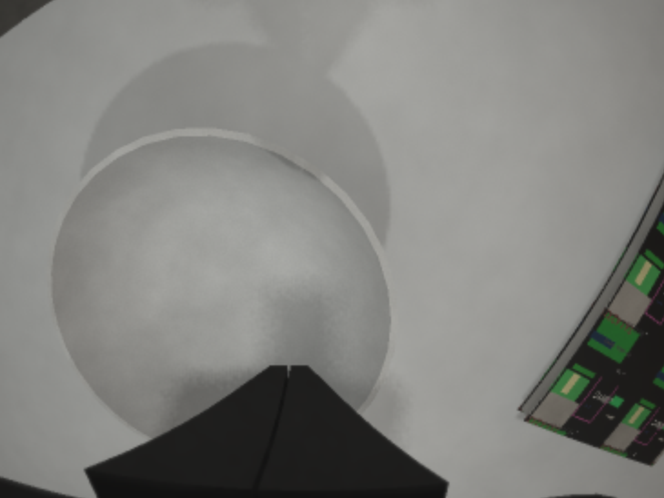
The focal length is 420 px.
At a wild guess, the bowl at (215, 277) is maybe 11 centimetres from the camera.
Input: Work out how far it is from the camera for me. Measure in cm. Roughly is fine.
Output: 21 centimetres
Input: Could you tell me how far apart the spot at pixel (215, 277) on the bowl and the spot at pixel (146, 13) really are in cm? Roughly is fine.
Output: 14 centimetres
